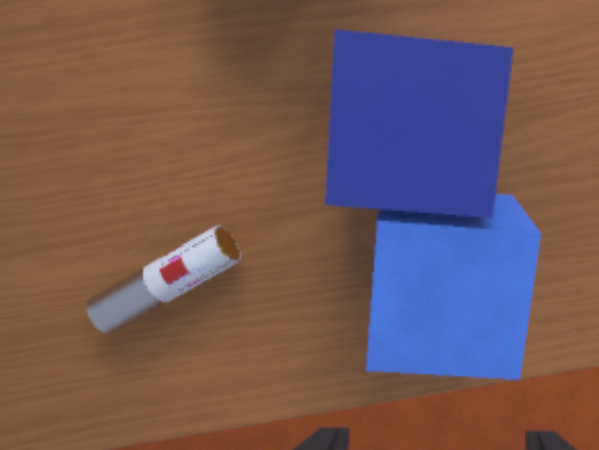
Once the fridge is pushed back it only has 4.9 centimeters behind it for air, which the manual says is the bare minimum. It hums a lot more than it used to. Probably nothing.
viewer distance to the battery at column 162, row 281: 27.1 centimeters
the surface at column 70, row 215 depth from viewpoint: 29 centimeters
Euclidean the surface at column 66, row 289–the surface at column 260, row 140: 11.3 centimeters
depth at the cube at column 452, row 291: 20.9 centimeters
